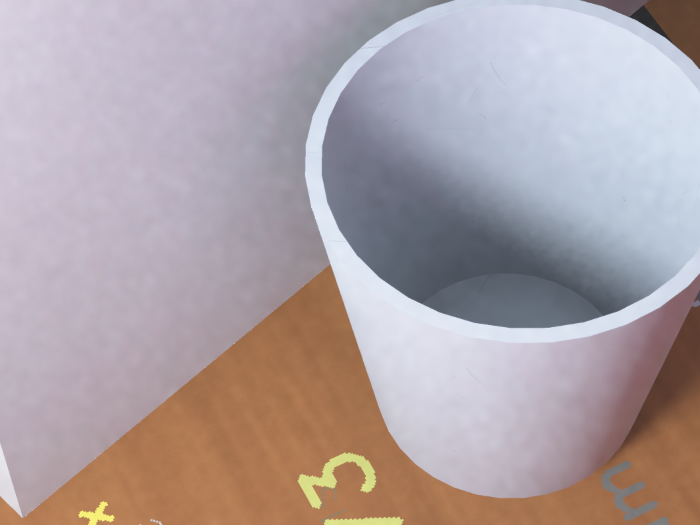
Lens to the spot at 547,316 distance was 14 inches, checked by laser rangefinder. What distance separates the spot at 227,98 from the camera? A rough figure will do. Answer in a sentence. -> That's 12 inches.
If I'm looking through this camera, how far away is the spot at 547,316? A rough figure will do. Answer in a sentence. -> The depth is 14 inches.
